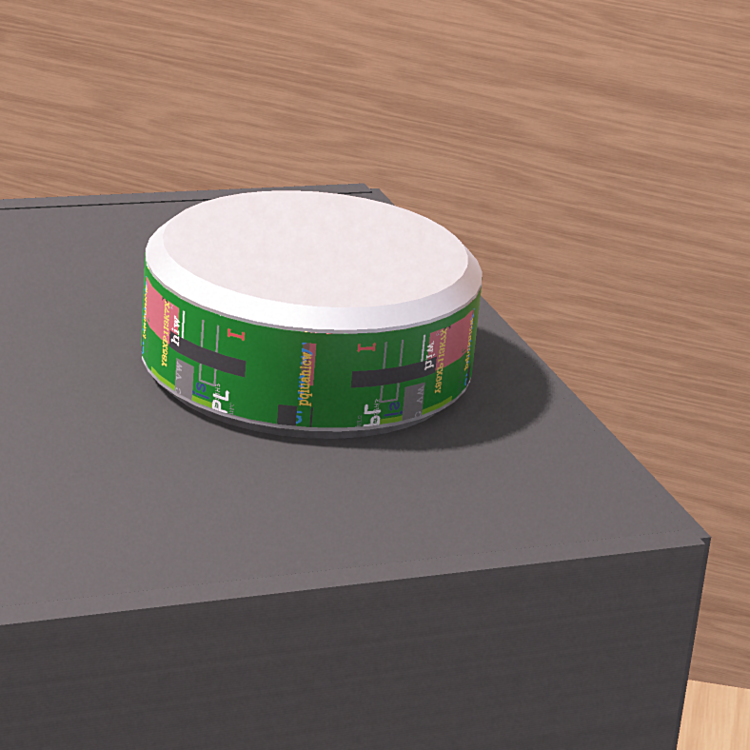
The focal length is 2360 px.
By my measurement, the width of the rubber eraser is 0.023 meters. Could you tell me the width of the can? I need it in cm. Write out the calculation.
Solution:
Distance ≈ 58.6 cm
Edge pixels: (143, 300), (476, 328)
Size in the image = sqrt((476 - 143)^2 + (328 - 300)^2) = 334 px
Actual size = distance * size in the image / focal length = 58.6 * 334 / 2360 = 8.3 cm
